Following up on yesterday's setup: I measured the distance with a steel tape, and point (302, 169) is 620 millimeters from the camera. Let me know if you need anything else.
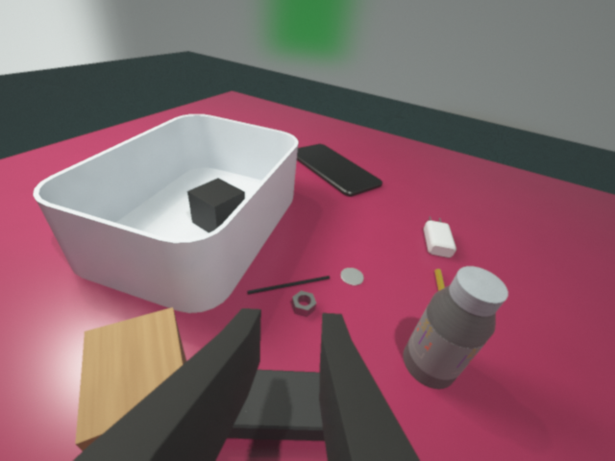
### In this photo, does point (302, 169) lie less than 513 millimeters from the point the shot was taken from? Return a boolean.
false

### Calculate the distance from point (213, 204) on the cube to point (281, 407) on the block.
250 millimeters

